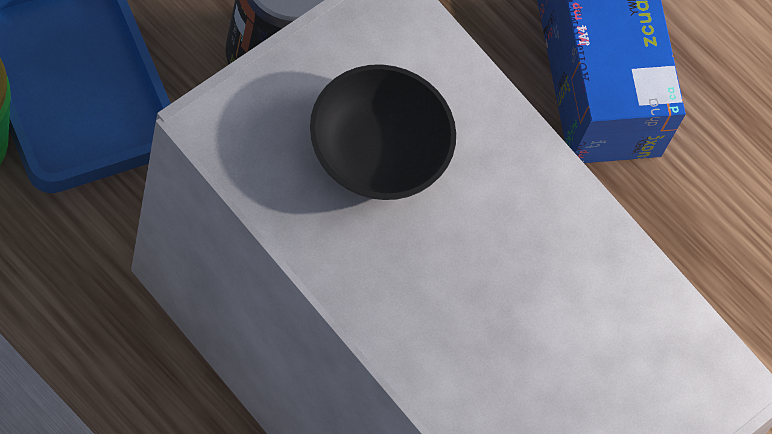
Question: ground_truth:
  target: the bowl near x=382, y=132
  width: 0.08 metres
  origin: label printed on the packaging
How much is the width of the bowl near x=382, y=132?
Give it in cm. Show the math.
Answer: Actual size = 8.0 cm (as stated)
There's nothing to calculate: the width is 8.0 cm.
